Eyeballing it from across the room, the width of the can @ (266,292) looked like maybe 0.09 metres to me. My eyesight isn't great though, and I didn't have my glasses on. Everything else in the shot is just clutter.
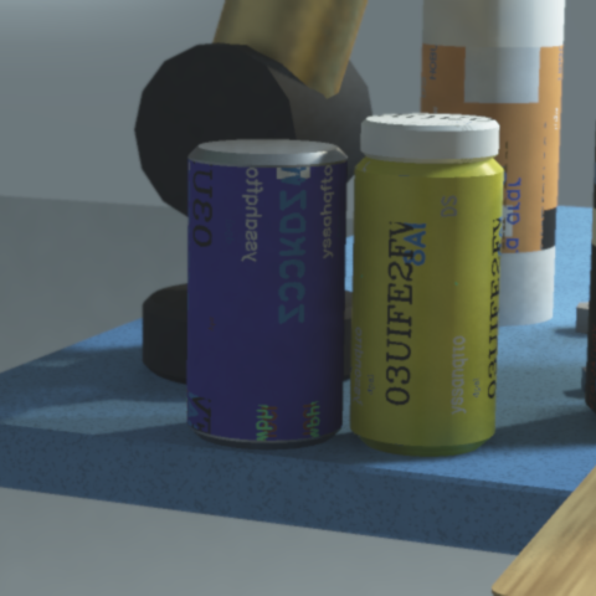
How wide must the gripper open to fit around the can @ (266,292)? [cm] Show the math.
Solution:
Distance from the camera ~ 83.9 cm
Edges: (188, 294), (344, 294)
Apparent span = 344 - 188 = 156 px
Focal length ~ 2030 px
Actual span = distance from the camera * apparent span / focal length = 83.9 * 156 / 2030 = 6.4 cm
